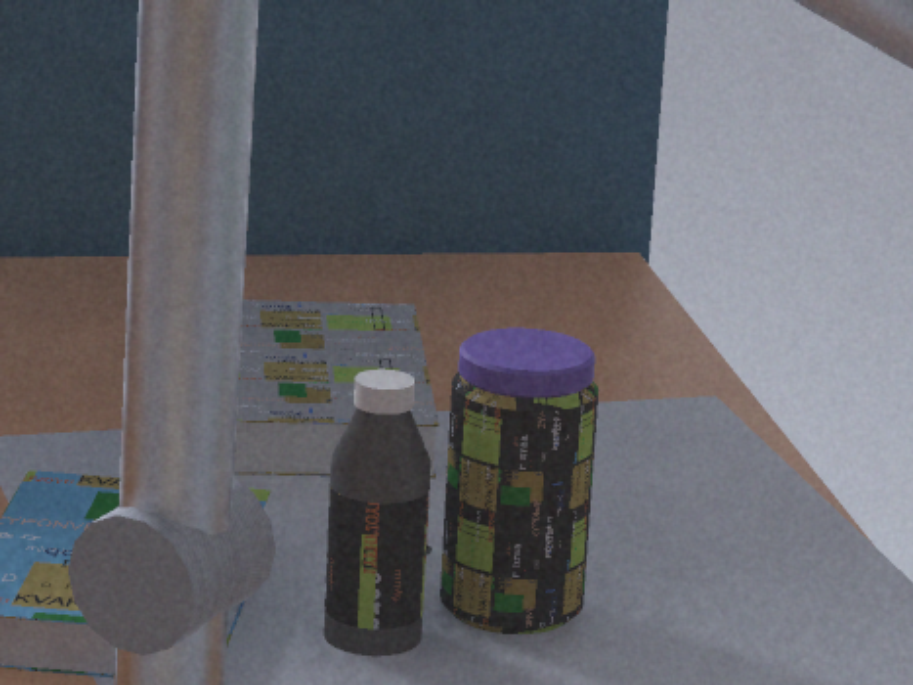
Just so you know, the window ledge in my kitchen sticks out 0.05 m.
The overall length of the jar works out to 0.16 m.
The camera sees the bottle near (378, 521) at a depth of 1.69 m.
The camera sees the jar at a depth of 1.72 m.
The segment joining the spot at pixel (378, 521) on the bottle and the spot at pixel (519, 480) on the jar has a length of 0.08 m.
